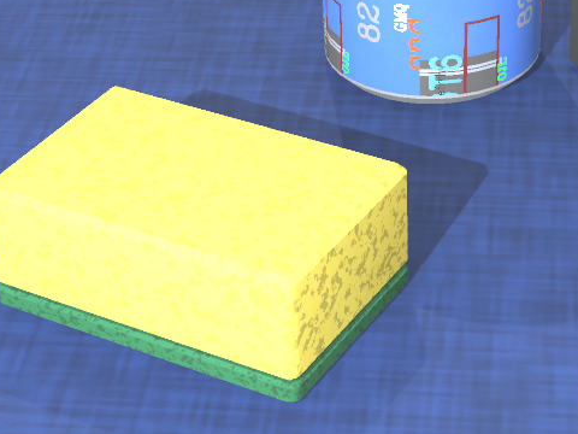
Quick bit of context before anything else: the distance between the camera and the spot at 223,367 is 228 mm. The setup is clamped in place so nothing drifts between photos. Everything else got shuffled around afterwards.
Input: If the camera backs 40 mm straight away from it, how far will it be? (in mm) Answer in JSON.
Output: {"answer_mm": 268}
